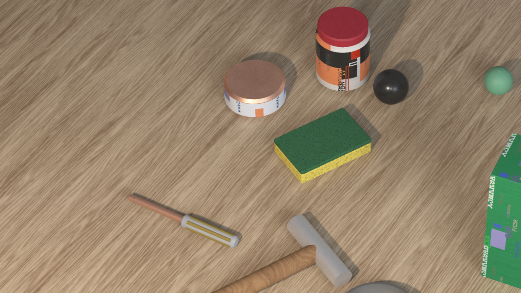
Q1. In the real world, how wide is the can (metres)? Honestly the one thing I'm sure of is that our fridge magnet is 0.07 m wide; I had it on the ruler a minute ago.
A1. 0.08 m

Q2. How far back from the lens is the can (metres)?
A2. 2.39 m

